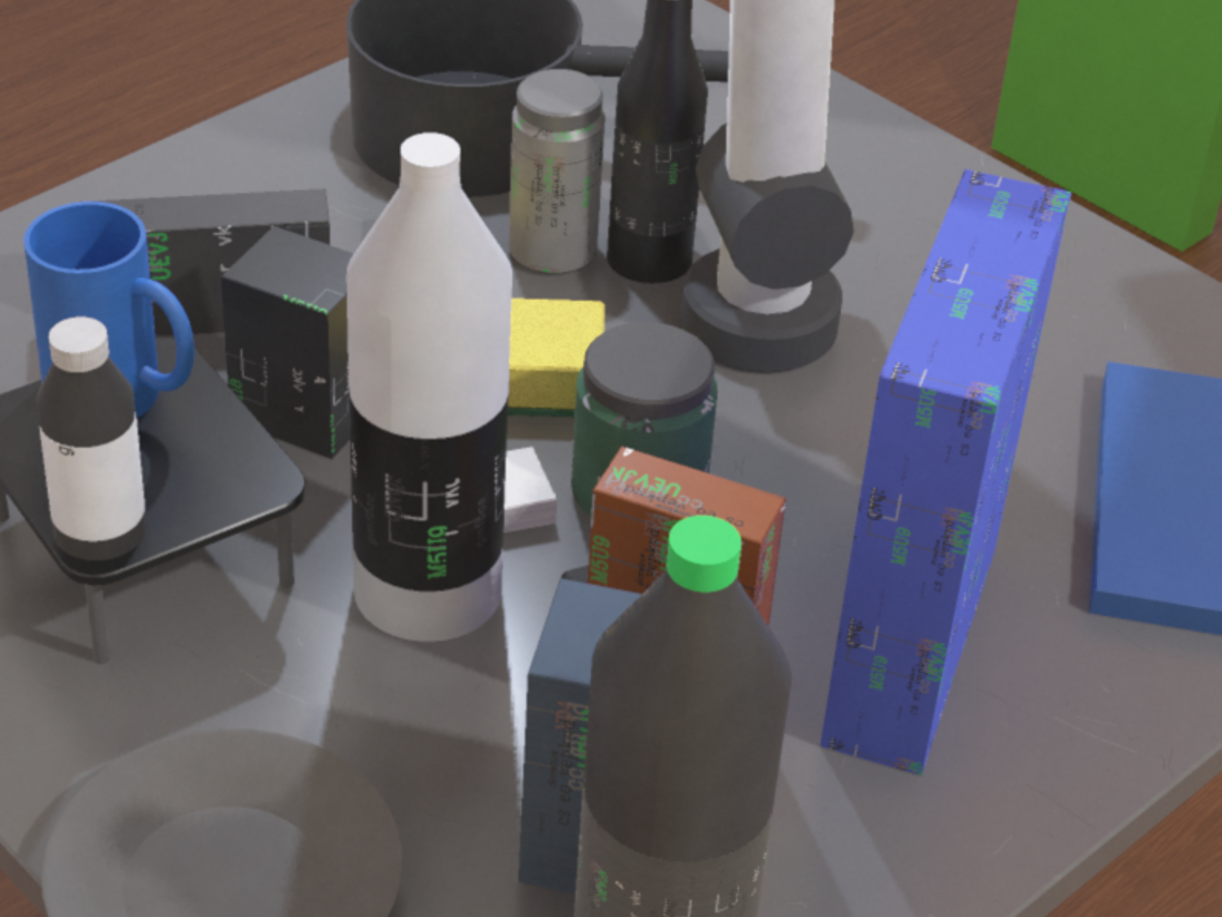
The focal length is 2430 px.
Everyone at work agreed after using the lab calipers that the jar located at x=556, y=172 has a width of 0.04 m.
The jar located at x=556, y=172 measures 0.04 m across.
